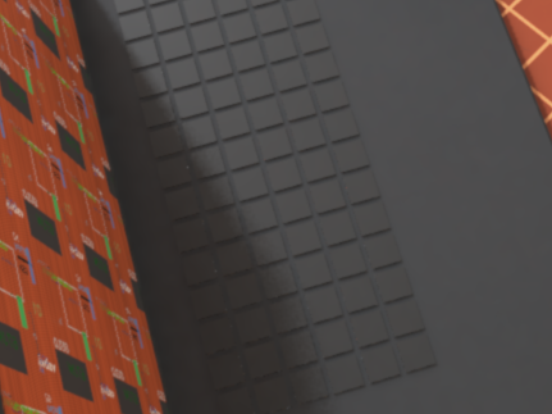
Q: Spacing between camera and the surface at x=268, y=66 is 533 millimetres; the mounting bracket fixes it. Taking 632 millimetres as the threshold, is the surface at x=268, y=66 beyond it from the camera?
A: no
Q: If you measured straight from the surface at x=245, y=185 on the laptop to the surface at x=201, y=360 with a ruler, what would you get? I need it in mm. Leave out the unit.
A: 79
